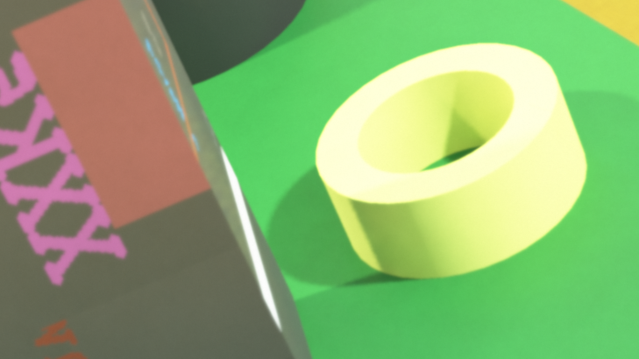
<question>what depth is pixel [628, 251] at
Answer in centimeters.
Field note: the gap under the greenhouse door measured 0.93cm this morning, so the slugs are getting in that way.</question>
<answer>43</answer>
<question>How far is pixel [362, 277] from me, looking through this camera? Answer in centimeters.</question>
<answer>45.3</answer>
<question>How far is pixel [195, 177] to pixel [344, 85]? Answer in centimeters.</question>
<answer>13.9</answer>
